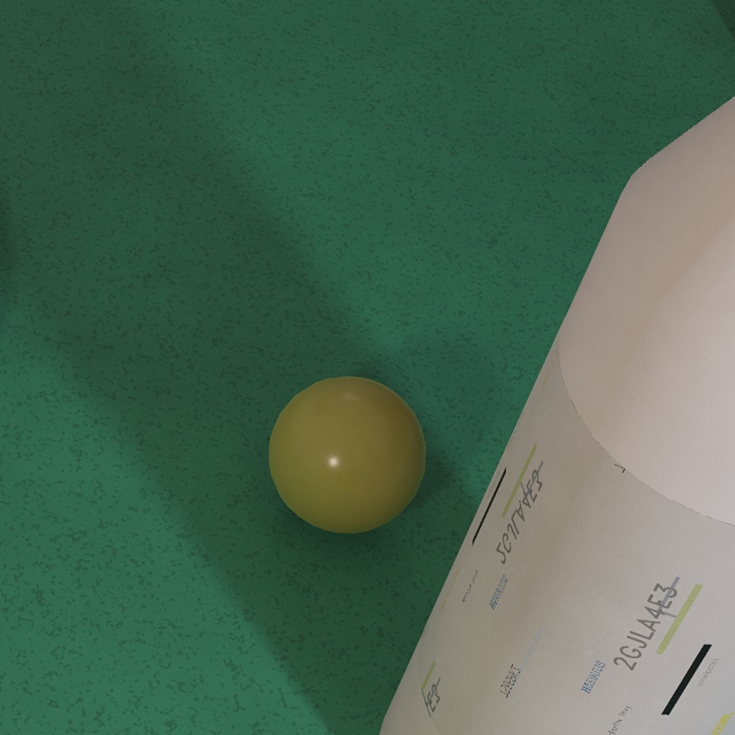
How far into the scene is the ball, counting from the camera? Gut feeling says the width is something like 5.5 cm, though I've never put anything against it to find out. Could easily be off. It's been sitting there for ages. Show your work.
True size ≈ 4.2 cm
Edges: (268, 454), (425, 454)
Apparent size = 425 - 268 = 157 px
Focal length ≈ 2200 px
Depth = focal length * true size / apparent size = 2200 * 4.2 / 157 = 58.9 cm
